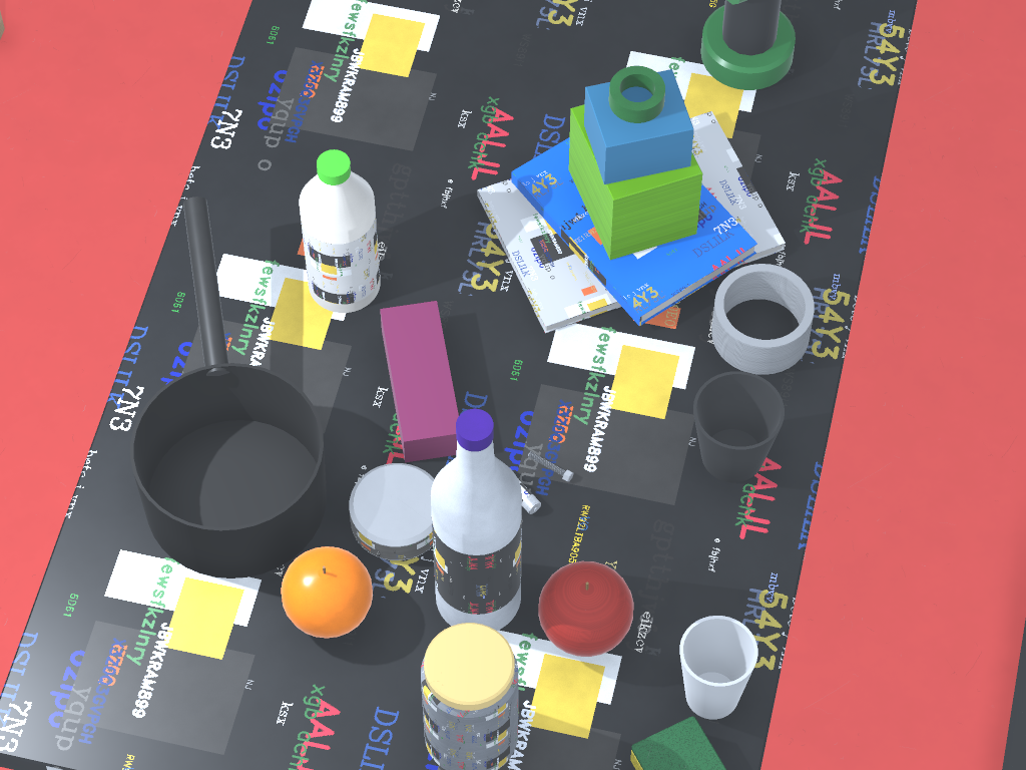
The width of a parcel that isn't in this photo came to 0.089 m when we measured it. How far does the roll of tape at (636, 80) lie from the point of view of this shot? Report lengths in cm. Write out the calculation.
Physical size ≈ 5.0 cm
Endpoints: (609, 94), (664, 94)
Apparent size = 664 - 609 = 55 px
Focal length ≈ 2780 px
Distance = focal length × physical size / apparent size = 2780 × 5.0 / 55 = 252.7 cm
